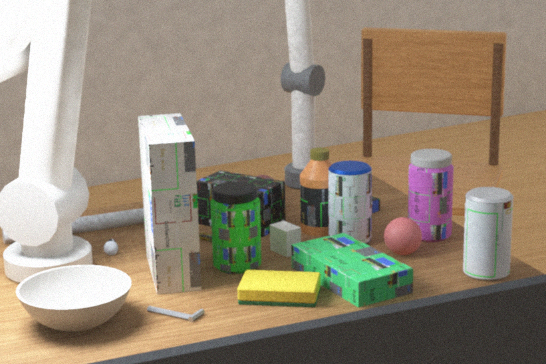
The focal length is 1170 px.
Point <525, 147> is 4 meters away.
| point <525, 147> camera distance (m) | 4 |
